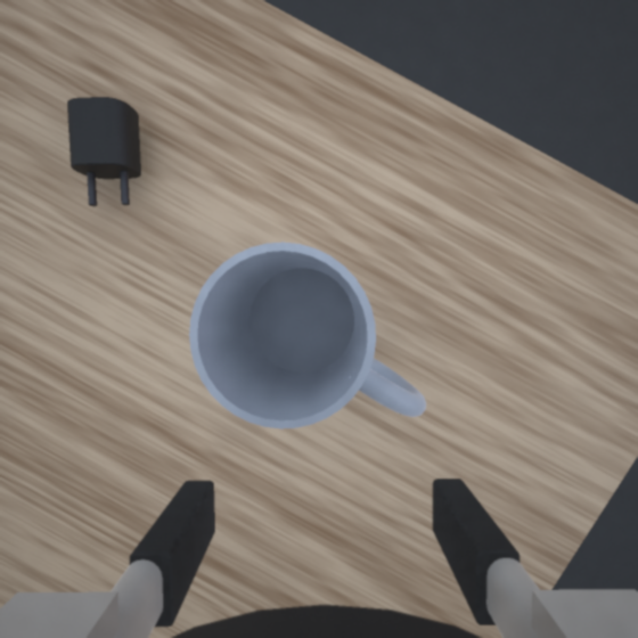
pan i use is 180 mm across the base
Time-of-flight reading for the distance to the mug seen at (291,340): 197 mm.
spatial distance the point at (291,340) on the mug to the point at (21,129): 185 mm
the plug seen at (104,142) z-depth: 175 mm
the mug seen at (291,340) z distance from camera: 197 mm
